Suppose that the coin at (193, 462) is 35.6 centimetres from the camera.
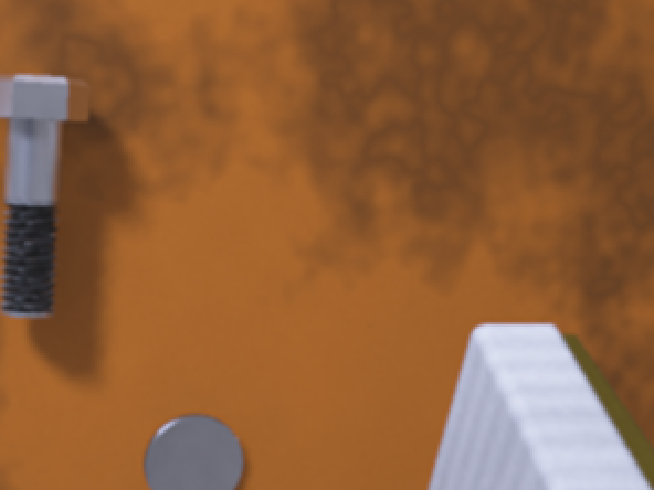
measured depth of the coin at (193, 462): 35.6 centimetres
